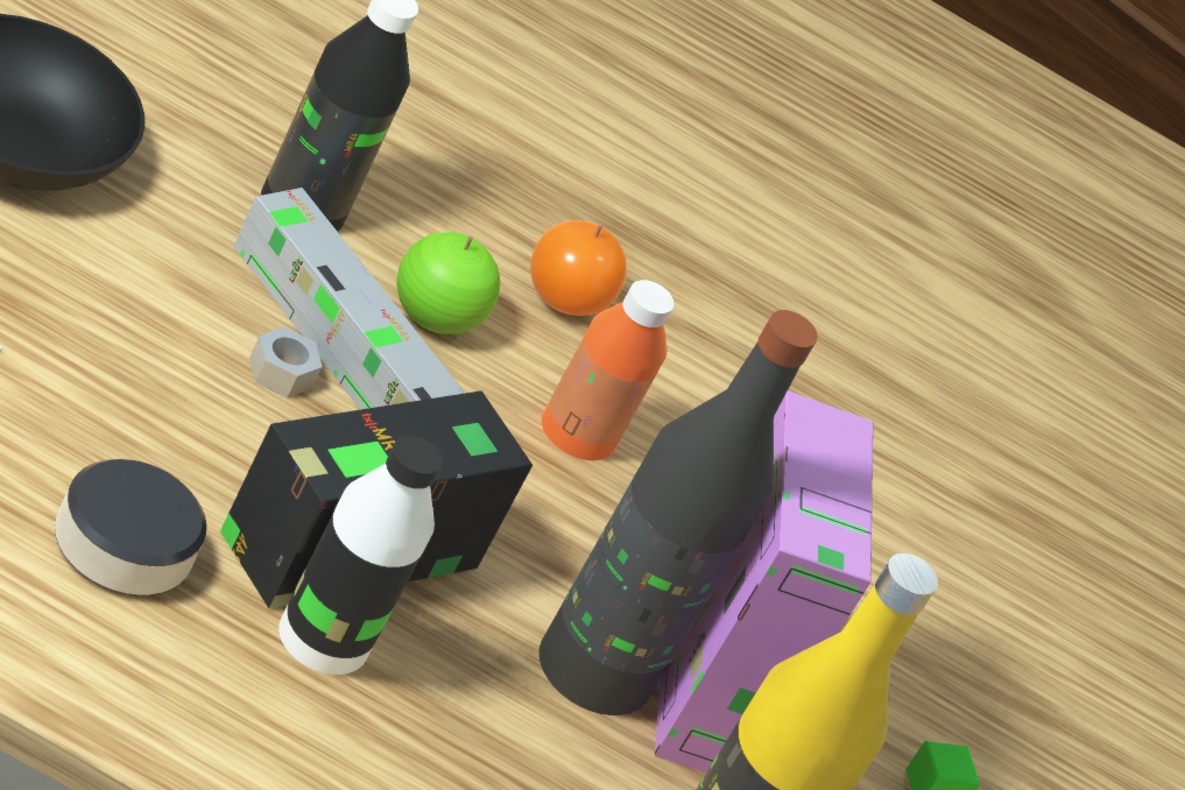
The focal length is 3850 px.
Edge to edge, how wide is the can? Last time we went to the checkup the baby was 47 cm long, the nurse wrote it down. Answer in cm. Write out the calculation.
Depth ≈ 225.8 cm
Opposite edges: (65, 499), (196, 555)
Size in the image = sqrt((196 - 65)^2 + (555 - 499)^2) = 142 px
True size = depth * size in the image / focal length = 225.8 * 142 / 3850 = 8.3 cm
